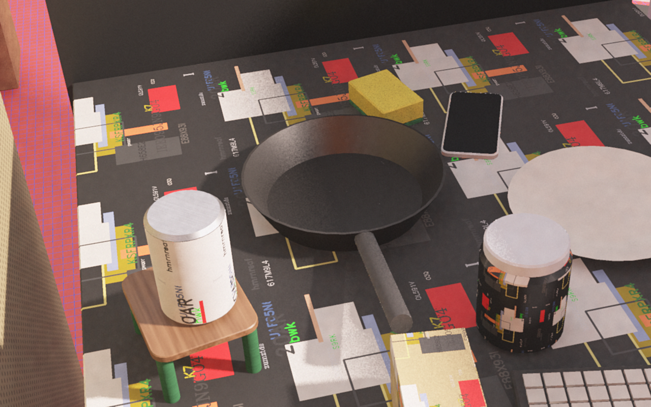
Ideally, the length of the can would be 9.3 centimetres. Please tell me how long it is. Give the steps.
Depth ≈ 92.5 cm
Opposite edges: (179, 191), (205, 323)
Size in pixels = √((205 − 179)² + (323 − 191)²) = 135 px
Focal length ≈ 990 px
True size = depth × size in pixels ÷ focal length = 92.5 × 135 ÷ 990 = 12.6 cm
